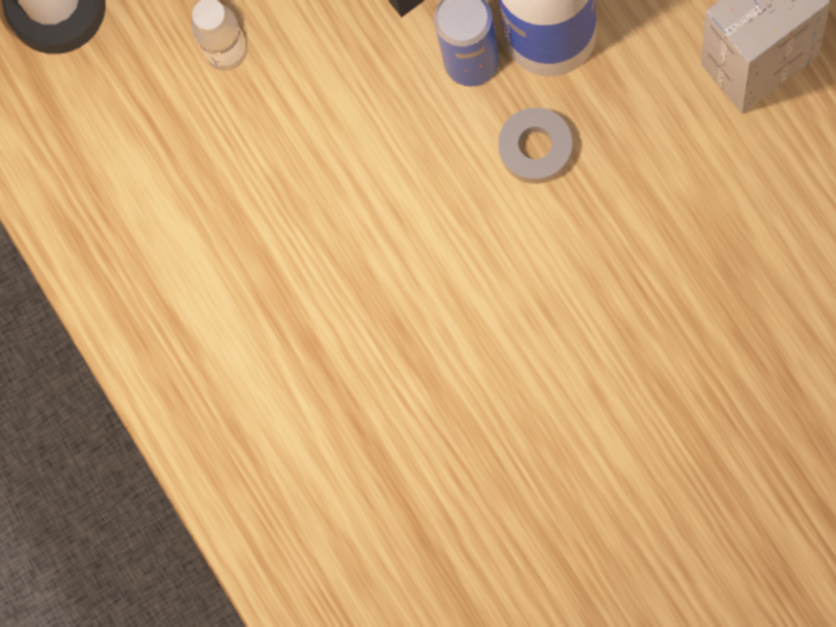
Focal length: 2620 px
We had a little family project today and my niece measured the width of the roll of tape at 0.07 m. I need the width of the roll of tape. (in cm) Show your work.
Real size = 7.0 cm (from the question)
No estimate is needed, so the answer is 7.0 cm.
